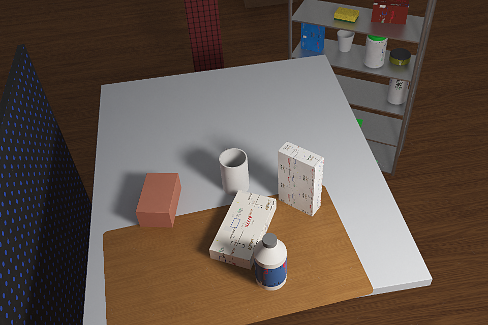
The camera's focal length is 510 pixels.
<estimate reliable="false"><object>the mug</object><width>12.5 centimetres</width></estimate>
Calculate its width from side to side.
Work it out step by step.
Depth ~ 126.5 cm
Edges: (221, 172), (247, 170)
Size in the image = sqrt((247 - 221)**2 + (172 - 170)**2) = 26 px
Physical size = depth * size in the image / focal length = 126.5 * 26 / 510 = 6.4 cm
